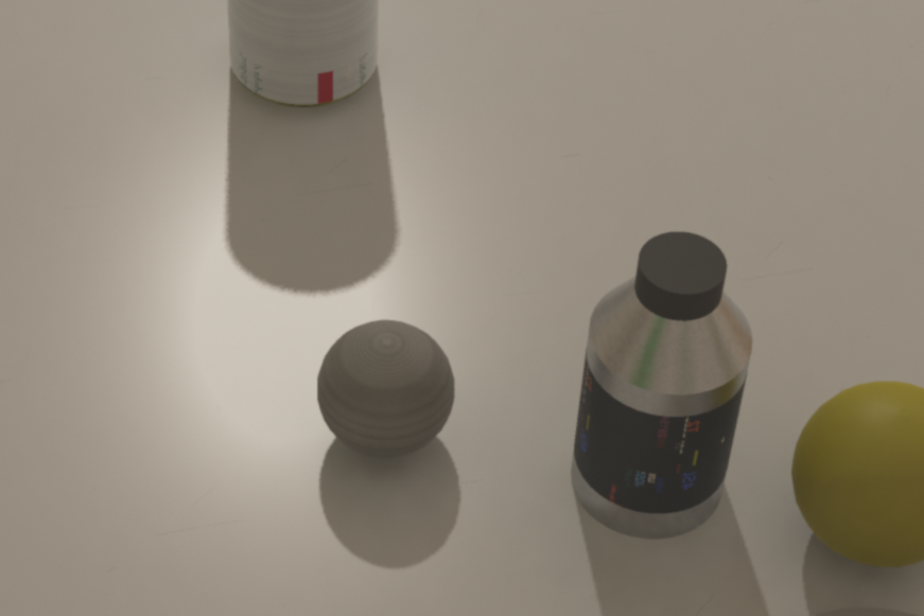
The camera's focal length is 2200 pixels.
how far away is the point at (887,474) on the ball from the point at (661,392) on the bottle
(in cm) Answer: 8.3 centimeters
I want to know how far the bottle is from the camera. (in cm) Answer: 74.8 centimeters
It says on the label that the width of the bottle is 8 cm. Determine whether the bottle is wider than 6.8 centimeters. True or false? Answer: True
